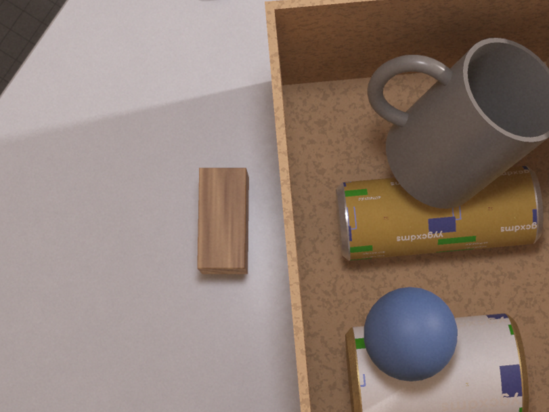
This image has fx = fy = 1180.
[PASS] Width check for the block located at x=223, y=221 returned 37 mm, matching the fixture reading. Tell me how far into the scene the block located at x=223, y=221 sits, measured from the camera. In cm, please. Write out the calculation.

True size = 3.7 cm (as stated)
Endpoints: (198, 220), (247, 221)
Size in pixels = sqrt((247 - 198)^2 + (221 - 220)^2) = 49 px
Distance = focal length * true size / size in pixels = 1180 * 3.7 / 49 = 89.1 cm
